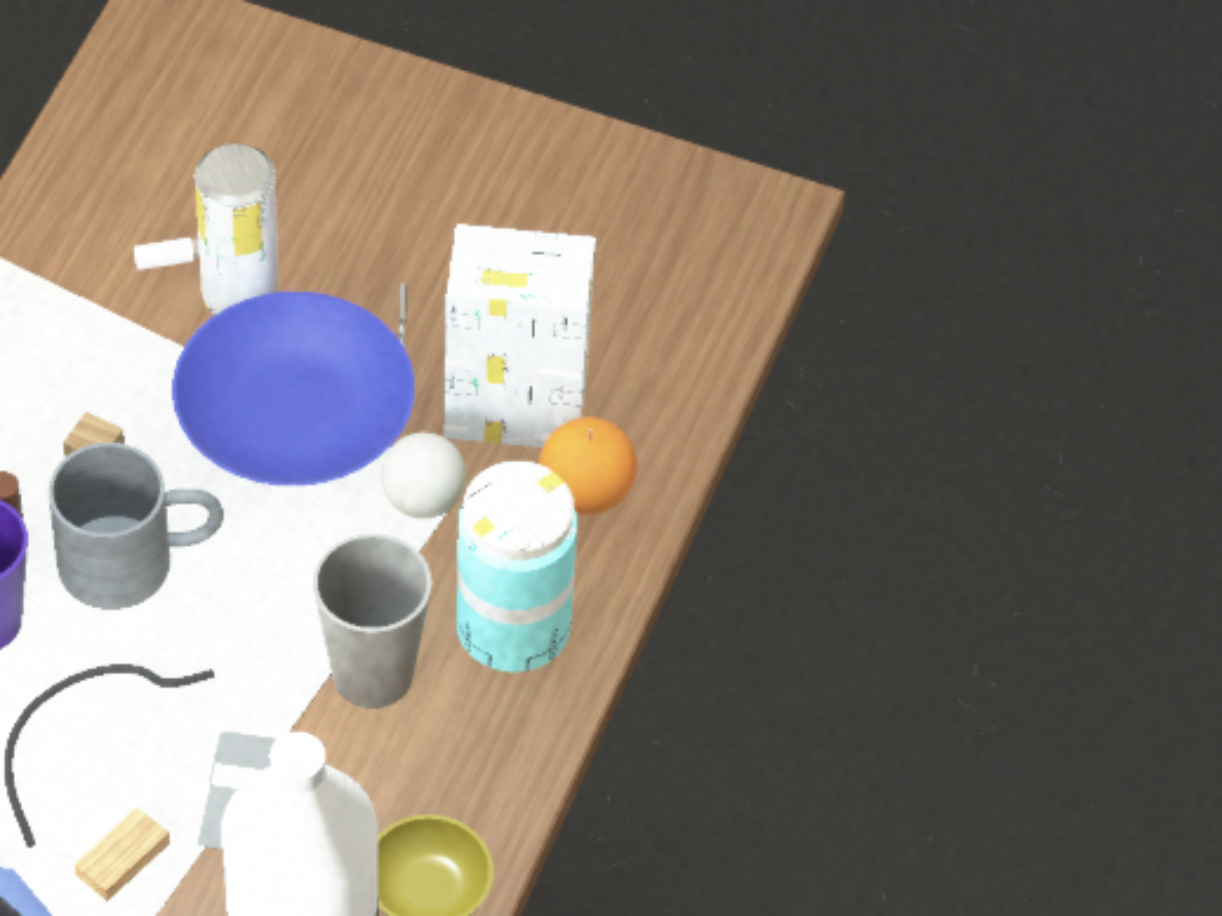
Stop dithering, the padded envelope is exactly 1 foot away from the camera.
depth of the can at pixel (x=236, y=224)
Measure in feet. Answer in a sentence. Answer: The camera is 9.1 feet from the can at pixel (x=236, y=224).
